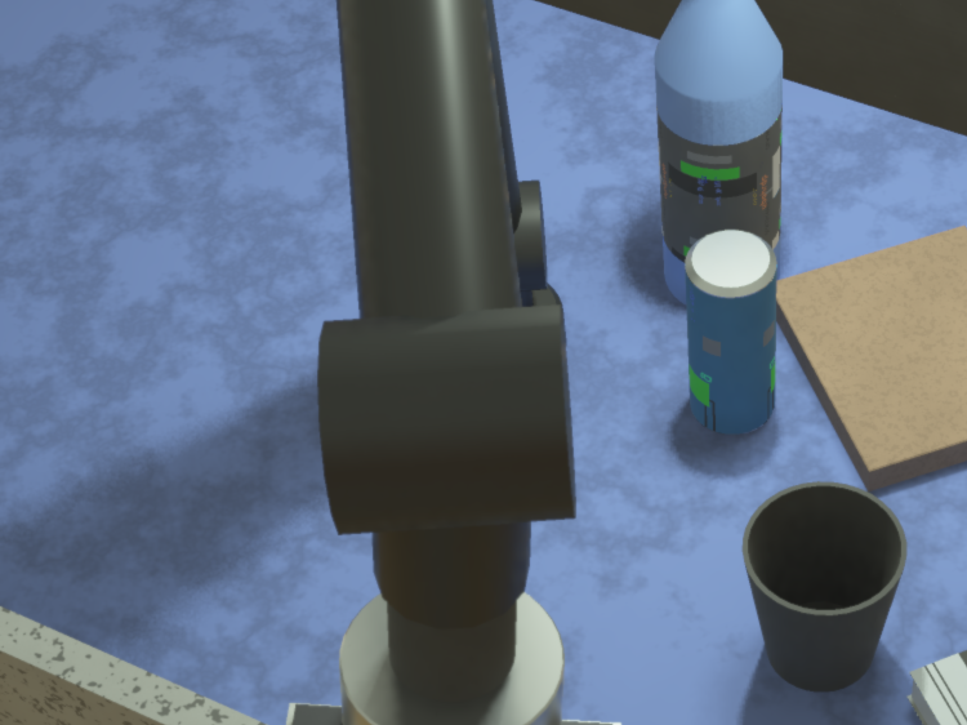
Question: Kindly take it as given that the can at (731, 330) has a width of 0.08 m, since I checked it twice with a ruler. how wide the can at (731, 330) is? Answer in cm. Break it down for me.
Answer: Physical size ≈ 8.0 cm (from the question)
So the width is 8.0 cm.
